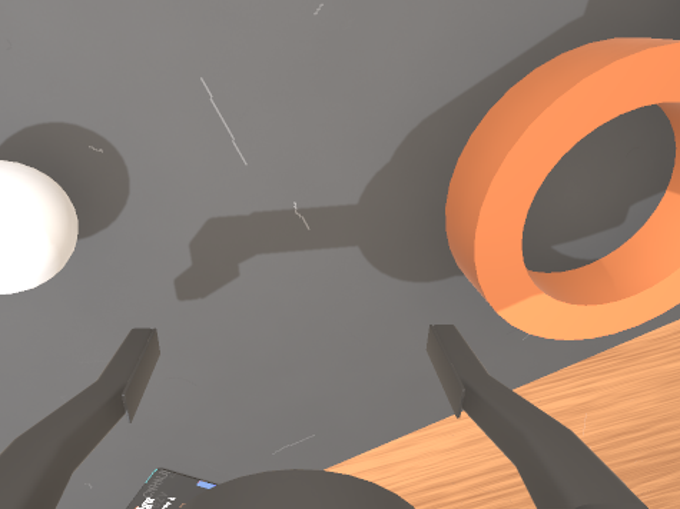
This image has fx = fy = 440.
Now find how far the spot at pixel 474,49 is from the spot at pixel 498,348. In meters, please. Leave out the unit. 0.135
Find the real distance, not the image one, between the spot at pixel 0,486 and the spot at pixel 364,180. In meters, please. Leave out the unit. 0.133
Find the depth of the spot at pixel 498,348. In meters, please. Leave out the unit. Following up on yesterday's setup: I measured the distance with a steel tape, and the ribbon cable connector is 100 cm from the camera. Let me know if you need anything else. 0.218
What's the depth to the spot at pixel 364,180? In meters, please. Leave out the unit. 0.162
